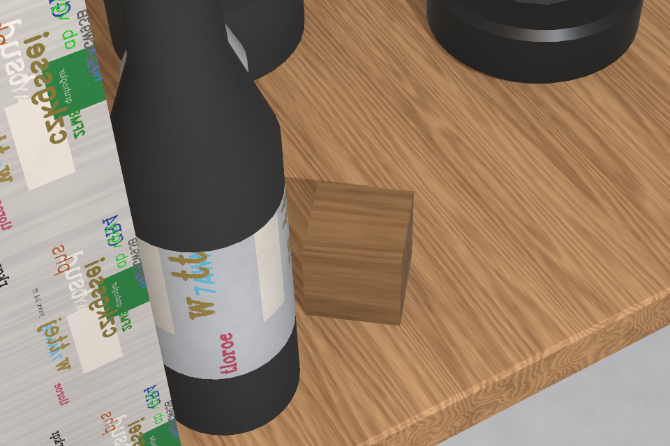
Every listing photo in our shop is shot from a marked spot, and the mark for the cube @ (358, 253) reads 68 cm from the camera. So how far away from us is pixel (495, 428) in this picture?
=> 160.4 cm
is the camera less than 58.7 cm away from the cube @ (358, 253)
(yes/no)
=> no
